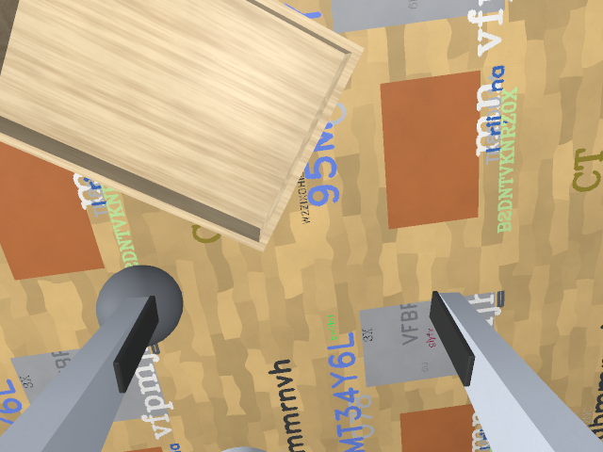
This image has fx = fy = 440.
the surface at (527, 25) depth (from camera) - 32.9 cm
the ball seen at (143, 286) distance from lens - 33.2 cm
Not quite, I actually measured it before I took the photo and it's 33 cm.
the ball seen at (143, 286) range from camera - 33 cm
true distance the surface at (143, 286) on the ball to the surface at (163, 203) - 6.5 cm
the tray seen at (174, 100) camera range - 33 cm
